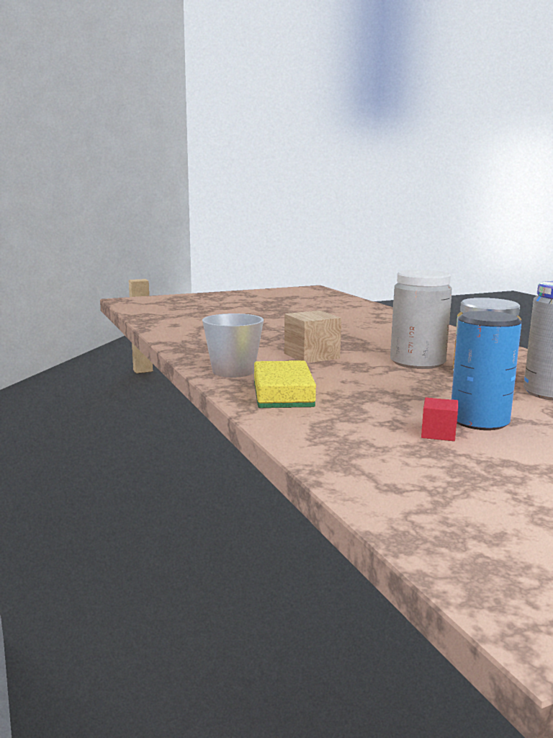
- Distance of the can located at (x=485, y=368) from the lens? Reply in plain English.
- I'd estimate 27.8 in.
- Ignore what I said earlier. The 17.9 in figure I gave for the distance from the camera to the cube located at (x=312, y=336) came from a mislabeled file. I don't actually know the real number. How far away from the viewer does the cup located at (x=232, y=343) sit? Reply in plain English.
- 35.1 in or so.
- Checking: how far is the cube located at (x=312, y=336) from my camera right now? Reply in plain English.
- I'd say 38.7 in.
